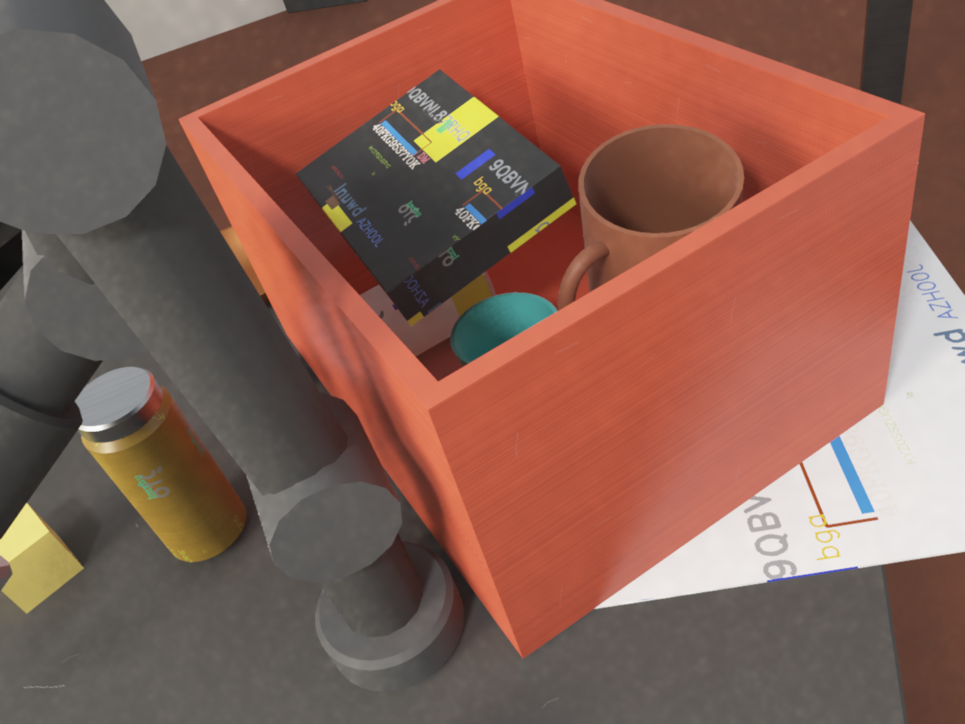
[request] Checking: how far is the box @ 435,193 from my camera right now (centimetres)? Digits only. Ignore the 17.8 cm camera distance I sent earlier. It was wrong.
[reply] 58.6
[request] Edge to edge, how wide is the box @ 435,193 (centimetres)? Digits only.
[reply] 13.8
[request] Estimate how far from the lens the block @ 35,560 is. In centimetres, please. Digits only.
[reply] 61.5
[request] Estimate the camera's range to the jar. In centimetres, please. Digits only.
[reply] 55.4
